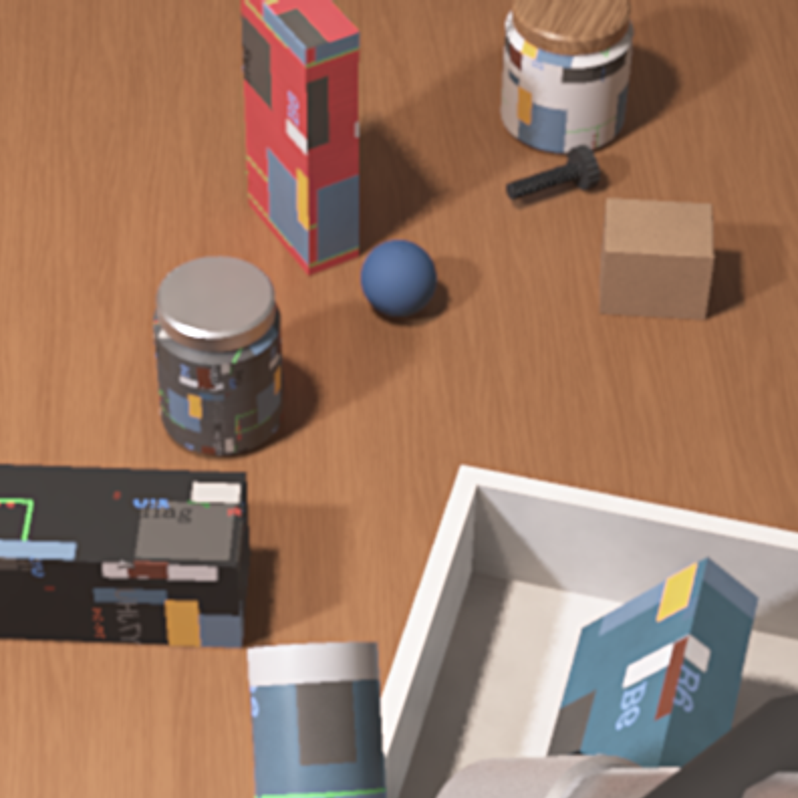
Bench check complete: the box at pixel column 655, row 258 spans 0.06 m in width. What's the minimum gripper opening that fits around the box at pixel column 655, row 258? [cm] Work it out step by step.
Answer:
Actual size = 6.0 cm, as given
No estimate is needed, so the answer is 6.0 cm.
